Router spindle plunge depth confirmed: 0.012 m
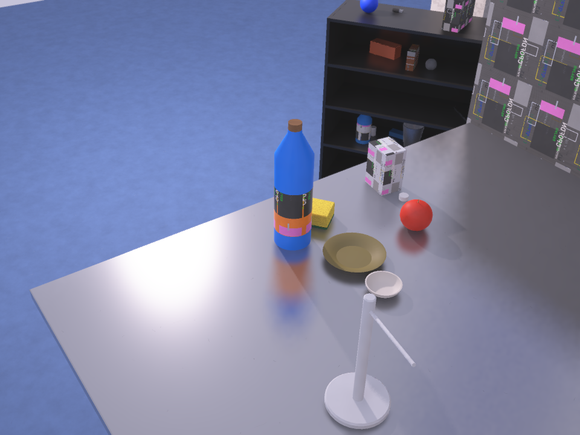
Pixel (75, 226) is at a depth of 2.77 m.
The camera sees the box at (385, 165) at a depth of 1.64 m.
